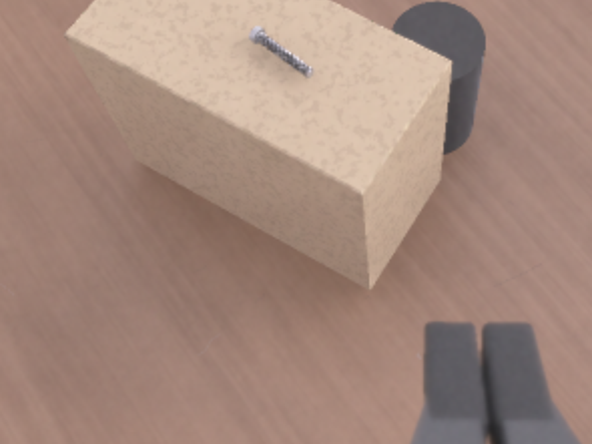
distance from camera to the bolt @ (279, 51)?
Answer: 315mm
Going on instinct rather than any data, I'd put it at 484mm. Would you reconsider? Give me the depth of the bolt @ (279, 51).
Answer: 315mm
